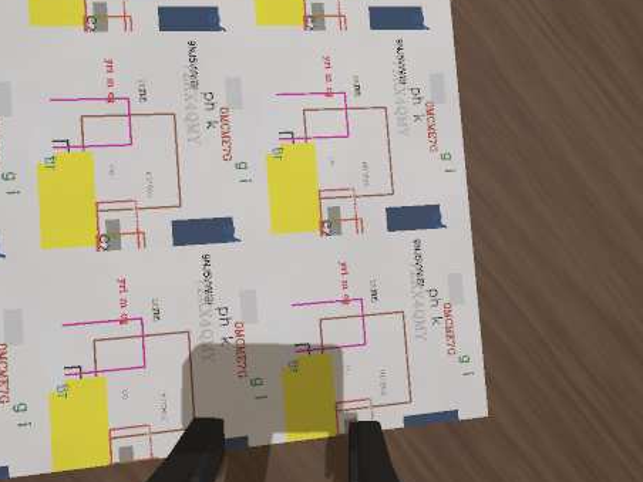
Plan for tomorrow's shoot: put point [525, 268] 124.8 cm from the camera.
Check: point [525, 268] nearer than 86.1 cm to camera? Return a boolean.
true

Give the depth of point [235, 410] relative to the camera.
21.2 cm

